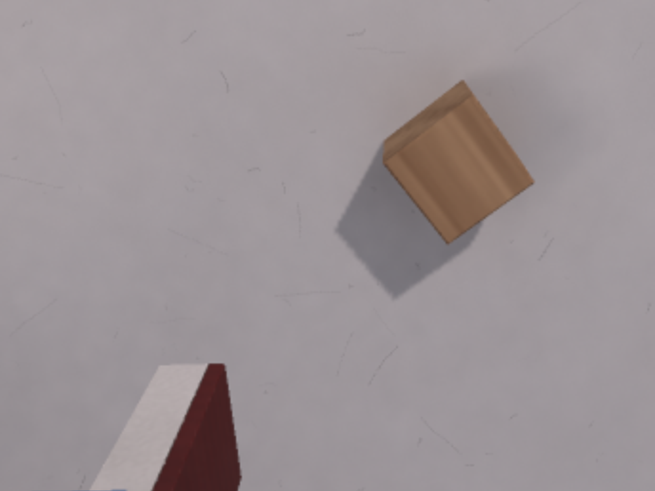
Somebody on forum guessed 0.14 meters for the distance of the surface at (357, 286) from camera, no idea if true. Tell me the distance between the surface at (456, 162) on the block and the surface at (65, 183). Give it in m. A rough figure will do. around 0.13 meters
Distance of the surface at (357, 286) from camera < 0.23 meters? no
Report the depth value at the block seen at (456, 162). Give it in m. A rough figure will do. around 0.23 meters
